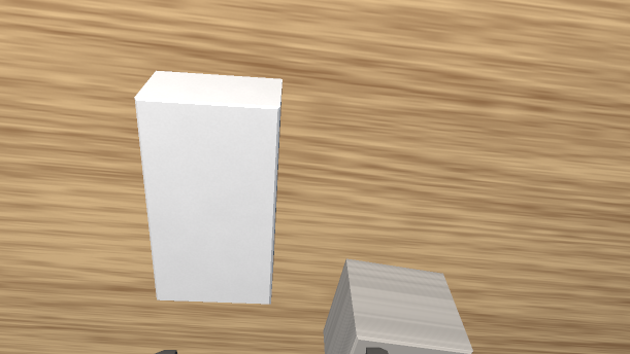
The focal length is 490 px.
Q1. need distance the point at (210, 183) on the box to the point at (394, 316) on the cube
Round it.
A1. Going straight from the point at (210, 183) on the box to the point at (394, 316) on the cube covers 9 cm.

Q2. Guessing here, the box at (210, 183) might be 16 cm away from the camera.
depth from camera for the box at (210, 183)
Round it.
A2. Measured from the camera, the box at (210, 183) is 17 cm away.

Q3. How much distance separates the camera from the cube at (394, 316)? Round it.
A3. The cube at (394, 316) is at a depth of 20 cm.

